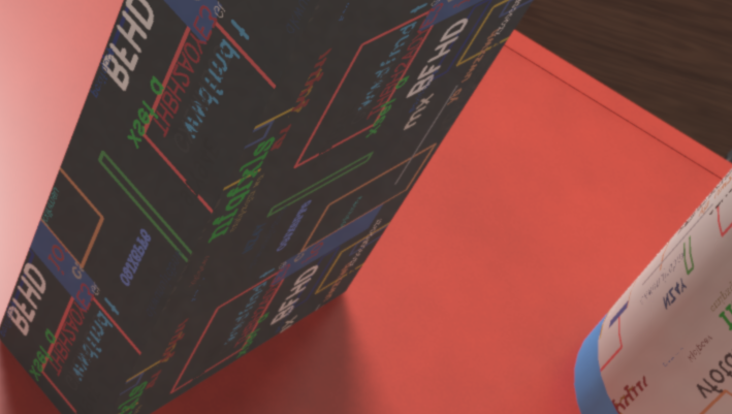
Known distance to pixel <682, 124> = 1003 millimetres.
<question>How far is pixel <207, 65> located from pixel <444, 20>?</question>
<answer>It comes to 46 millimetres.</answer>
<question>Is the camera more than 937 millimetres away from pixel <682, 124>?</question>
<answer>Yep</answer>
